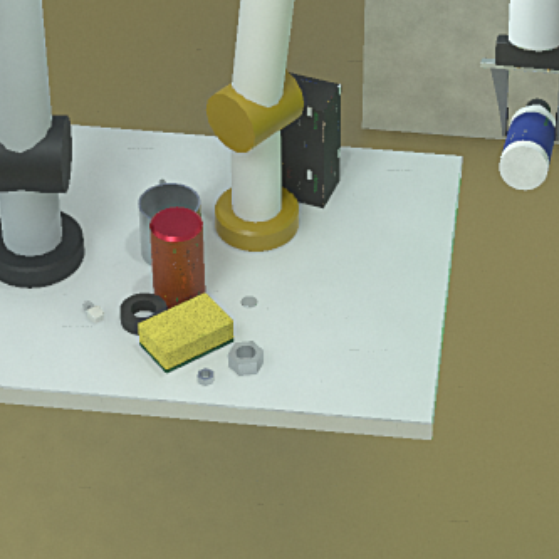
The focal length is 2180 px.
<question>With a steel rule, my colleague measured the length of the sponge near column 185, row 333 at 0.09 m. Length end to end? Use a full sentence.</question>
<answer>The overall length of the sponge near column 185, row 333 works out to 0.09 m.</answer>
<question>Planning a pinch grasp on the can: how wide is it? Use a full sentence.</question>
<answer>For the can, the width is 0.05 m.</answer>
